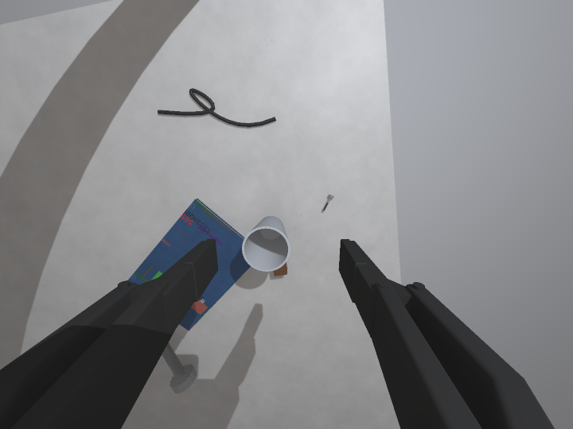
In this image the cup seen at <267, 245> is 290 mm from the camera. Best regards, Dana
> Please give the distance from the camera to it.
290 mm.
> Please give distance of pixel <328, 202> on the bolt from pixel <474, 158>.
Straight line: 822 mm.
